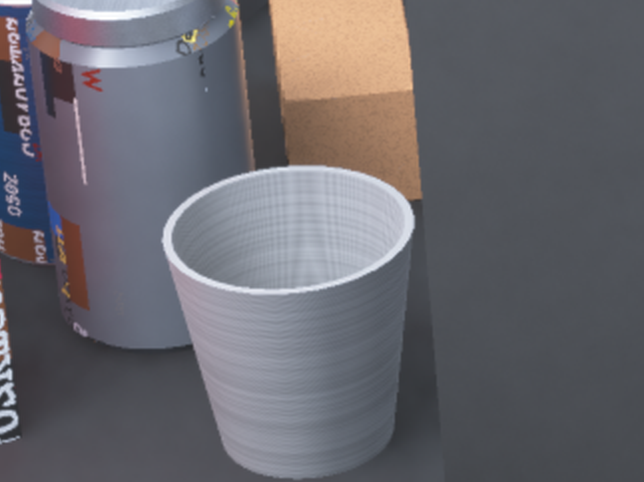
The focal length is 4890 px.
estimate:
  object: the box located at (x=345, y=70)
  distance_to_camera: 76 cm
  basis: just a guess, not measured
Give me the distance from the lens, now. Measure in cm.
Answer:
The depth is 190 cm.
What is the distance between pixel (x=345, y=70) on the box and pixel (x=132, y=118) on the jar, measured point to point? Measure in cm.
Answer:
roughly 15 cm
